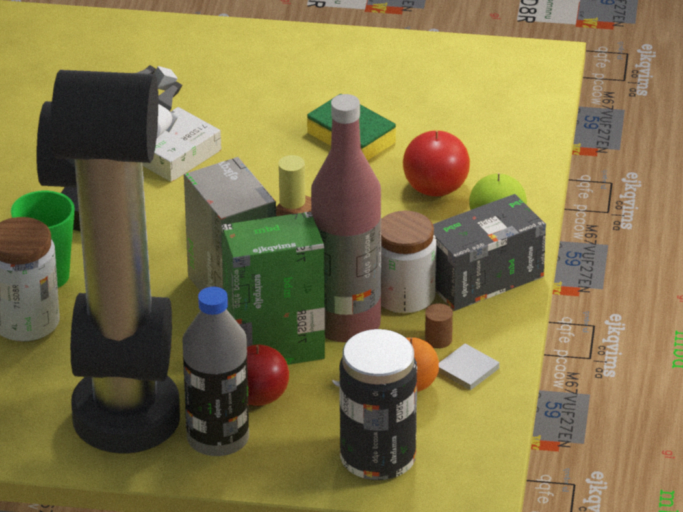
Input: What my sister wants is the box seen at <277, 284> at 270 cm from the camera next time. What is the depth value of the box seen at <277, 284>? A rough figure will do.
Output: roughly 378 cm
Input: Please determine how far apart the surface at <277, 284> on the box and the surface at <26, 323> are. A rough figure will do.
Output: roughly 29 cm
